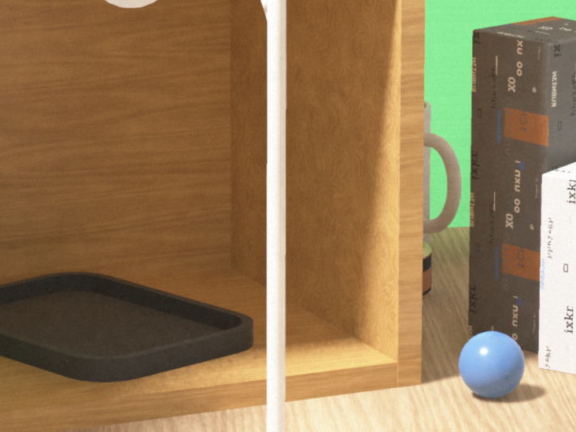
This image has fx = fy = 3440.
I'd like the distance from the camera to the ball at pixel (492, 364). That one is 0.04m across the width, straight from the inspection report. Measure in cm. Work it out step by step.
Physical size = 4.0 cm (as stated)
Endpoints: (459, 364), (524, 364)
Apparent size = 524 - 459 = 65 px
Depth = focal length * physical size / apparent size = 3440 * 4.0 / 65 = 211.7 cm
